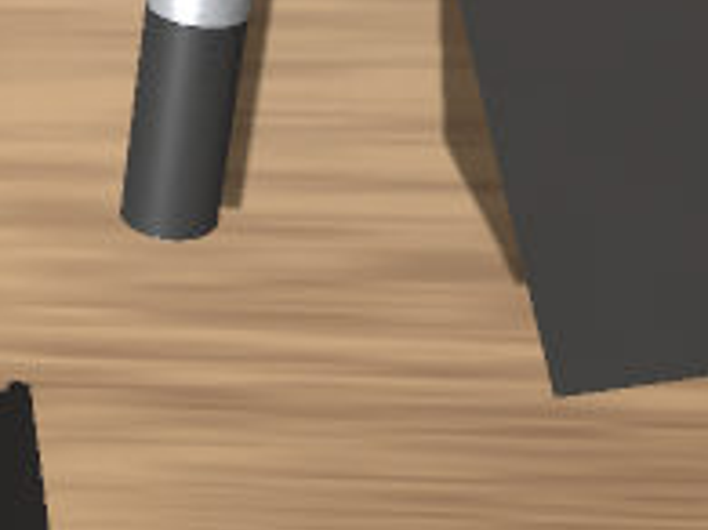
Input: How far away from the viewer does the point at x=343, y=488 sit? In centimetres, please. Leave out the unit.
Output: 21.7
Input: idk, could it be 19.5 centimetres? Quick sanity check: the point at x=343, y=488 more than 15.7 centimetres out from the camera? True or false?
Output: true
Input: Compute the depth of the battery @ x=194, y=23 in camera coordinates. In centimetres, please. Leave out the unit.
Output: 18.1
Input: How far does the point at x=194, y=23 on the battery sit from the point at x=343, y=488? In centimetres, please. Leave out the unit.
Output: 6.3
